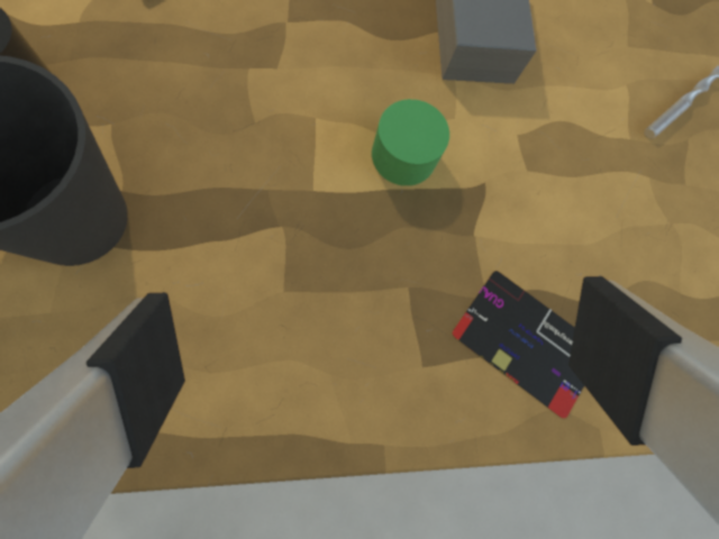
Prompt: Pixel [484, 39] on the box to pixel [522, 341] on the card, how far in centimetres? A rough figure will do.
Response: 20 cm

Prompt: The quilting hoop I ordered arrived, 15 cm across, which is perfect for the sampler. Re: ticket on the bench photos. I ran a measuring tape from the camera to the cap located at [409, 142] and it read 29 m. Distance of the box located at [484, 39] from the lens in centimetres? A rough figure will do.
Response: 31 cm

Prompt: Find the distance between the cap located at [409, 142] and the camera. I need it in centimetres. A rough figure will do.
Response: I think there's been a mix-up: it looks like 29 cm, not 29 m.

